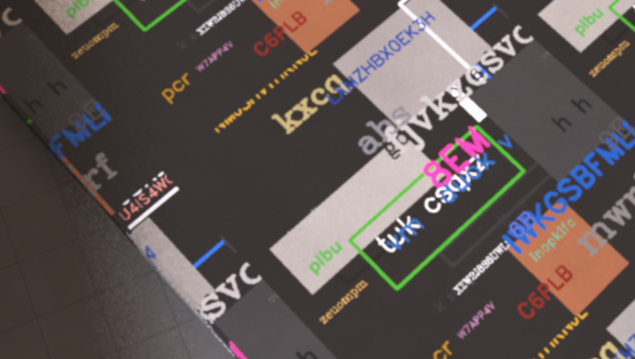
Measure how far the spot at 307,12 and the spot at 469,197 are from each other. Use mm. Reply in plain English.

Going straight from the spot at 307,12 to the spot at 469,197 covers 61 mm.

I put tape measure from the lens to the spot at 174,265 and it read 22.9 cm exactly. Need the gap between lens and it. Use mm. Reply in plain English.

The z-distance from the camera to the spot at 174,265 is 229 mm.

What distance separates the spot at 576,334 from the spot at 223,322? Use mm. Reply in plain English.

In the real scene, the spot at 576,334 and the spot at 223,322 are separated by 77 mm, point to point.

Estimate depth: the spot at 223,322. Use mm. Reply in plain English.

The depth of the spot at 223,322 is 224 mm.

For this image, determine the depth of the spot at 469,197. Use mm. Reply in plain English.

The spot at 469,197 is at a depth of 233 mm.

